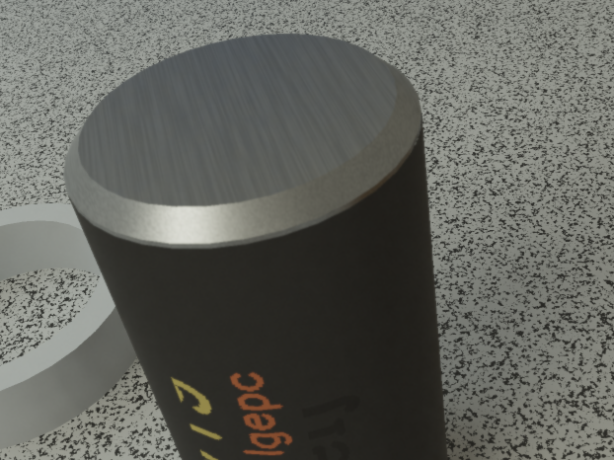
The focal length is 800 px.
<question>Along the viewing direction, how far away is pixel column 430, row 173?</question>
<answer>32.7 centimeters.</answer>
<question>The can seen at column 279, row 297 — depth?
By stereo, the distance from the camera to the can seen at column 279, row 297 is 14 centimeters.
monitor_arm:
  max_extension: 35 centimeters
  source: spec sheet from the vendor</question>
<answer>14 centimeters.</answer>
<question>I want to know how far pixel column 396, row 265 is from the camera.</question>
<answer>15.1 centimeters.</answer>
